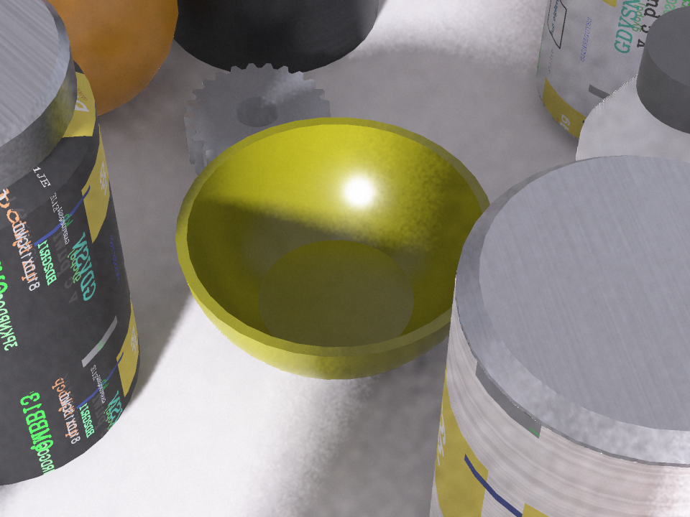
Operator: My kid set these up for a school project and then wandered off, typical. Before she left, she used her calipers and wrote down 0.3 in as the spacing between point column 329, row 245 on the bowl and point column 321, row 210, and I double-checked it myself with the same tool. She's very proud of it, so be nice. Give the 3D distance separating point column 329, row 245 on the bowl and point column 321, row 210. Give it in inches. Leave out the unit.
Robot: 0.3
